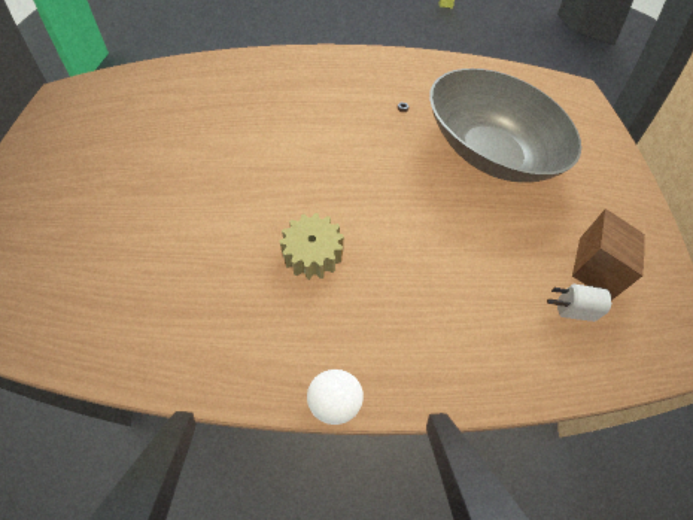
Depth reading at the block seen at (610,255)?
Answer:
28.4 cm.
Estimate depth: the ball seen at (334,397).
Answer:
23.5 cm.
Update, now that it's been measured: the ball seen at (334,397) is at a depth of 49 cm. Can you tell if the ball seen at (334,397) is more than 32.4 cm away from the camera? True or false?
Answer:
True.
